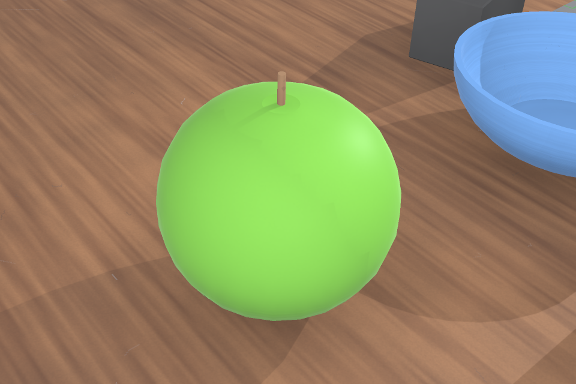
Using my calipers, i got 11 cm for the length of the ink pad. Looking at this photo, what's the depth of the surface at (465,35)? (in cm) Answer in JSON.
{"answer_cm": 33.2}

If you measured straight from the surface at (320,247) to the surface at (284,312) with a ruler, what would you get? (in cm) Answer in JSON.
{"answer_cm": 2.8}

